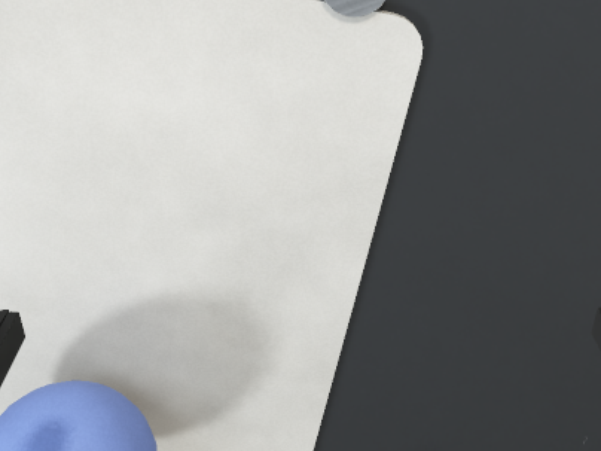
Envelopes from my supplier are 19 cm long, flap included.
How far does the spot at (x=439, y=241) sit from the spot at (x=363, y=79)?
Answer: 6.1 cm
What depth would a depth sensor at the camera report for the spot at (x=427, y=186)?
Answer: 21.5 cm
